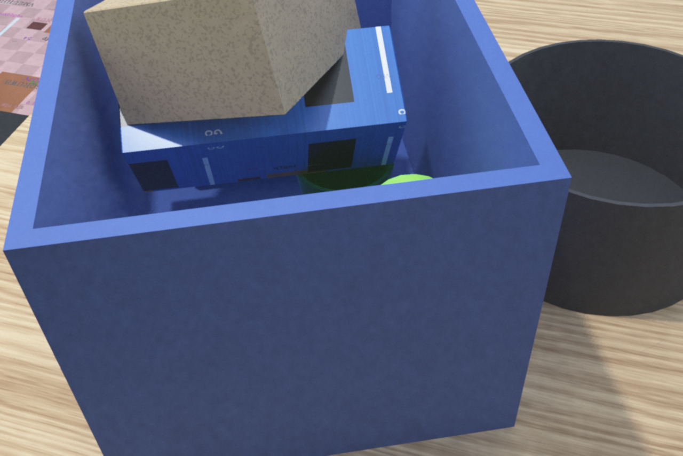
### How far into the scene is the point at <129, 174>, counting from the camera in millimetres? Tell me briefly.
Maybe 621 millimeters.

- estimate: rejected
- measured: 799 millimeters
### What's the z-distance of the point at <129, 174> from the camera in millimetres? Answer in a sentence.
You said it's 799 millimeters.

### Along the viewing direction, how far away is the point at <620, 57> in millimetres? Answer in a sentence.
The camera is 832 millimeters from the point at <620, 57>.

